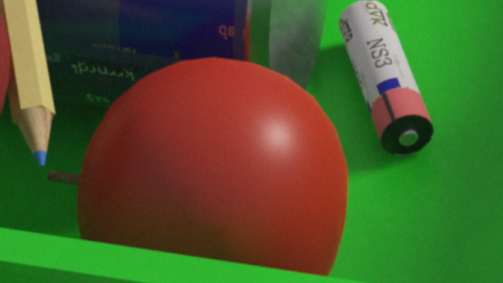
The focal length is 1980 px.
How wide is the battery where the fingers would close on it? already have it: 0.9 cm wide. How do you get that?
Real size = 0.9 cm (from the question)
No estimate is needed, so the answer is 0.9 cm.
